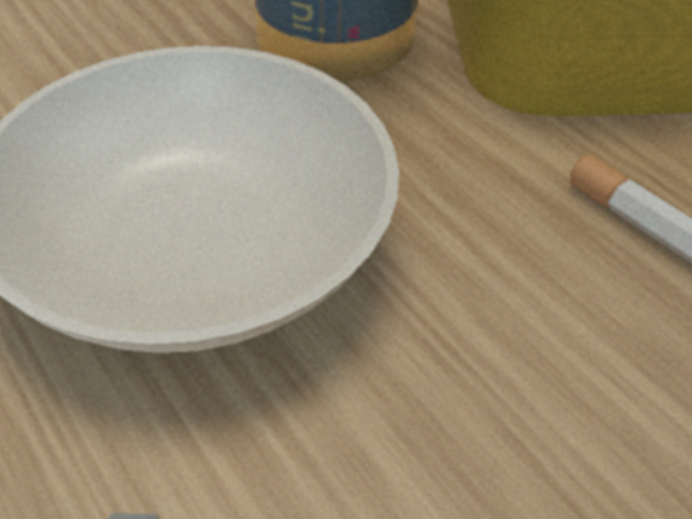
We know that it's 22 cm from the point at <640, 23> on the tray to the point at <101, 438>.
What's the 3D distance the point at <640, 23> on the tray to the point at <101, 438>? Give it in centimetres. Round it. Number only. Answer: 22
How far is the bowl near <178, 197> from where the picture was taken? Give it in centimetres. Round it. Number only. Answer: 30
